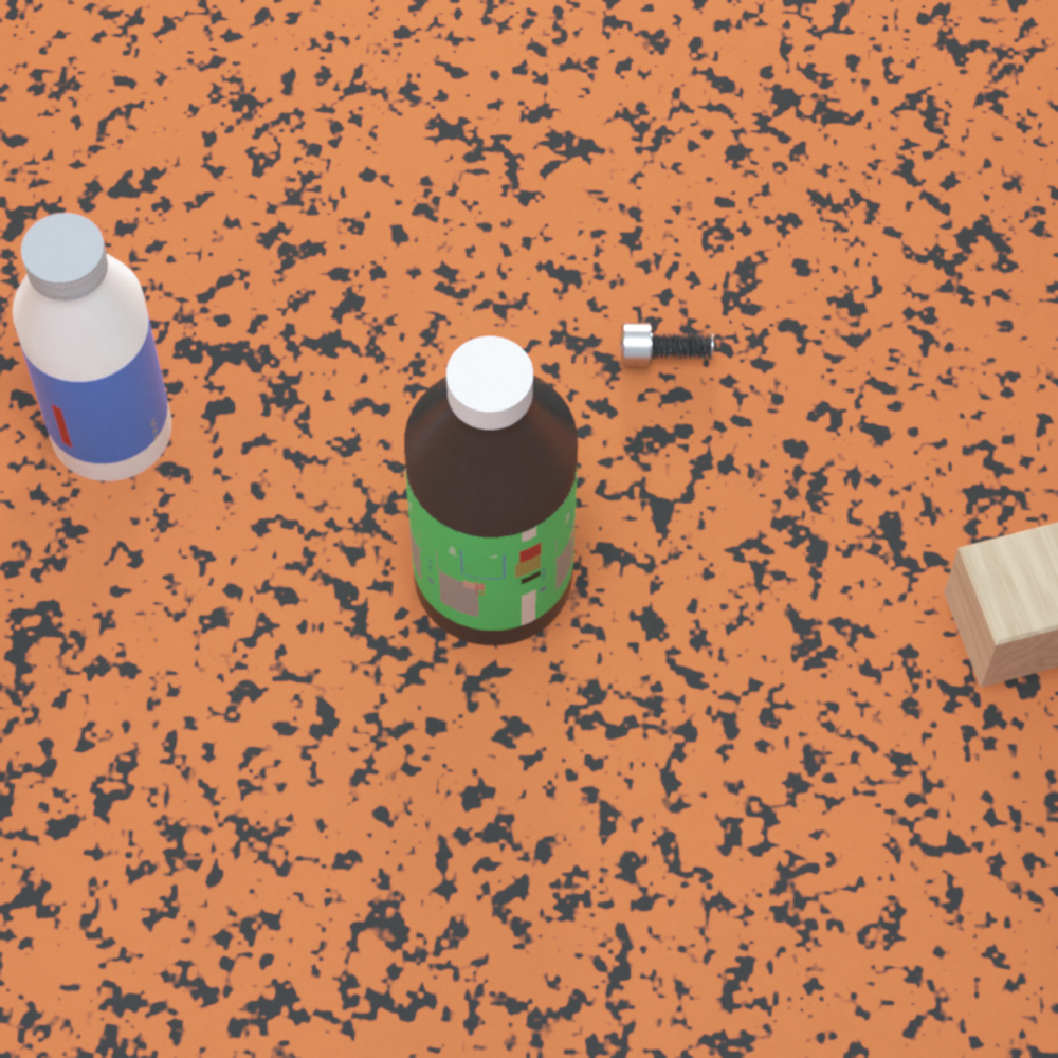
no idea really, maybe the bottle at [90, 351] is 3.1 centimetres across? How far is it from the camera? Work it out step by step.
Real size ≈ 4.8 cm
Edges: (27, 364), (150, 328)
Size in the image = √((150 − 27)² + (364 − 328)²) = 128 px
Focal length ≈ 2810 px
Depth = focal length × real size ÷ size in the image = 2810 × 4.8 ÷ 128 = 105.4 cm
